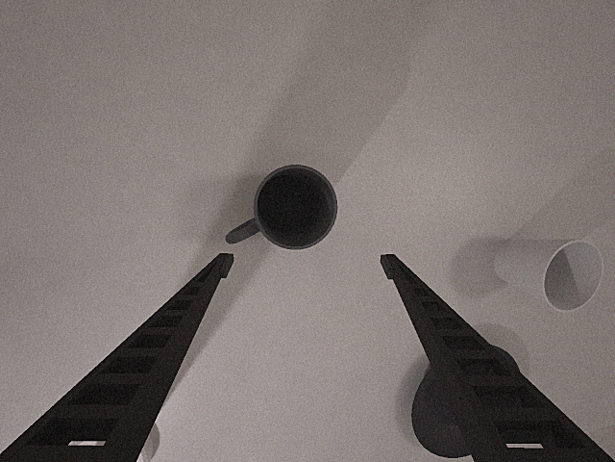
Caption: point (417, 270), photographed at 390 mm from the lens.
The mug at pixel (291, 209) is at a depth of 338 mm.
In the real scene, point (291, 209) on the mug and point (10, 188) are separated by 309 mm, point to point.
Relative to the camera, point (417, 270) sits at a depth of 390 mm.
